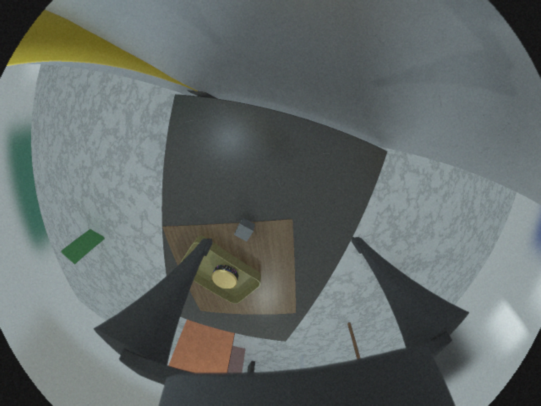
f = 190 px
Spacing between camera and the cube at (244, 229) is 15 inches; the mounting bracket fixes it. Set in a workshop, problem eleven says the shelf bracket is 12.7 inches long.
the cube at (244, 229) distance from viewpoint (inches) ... 15
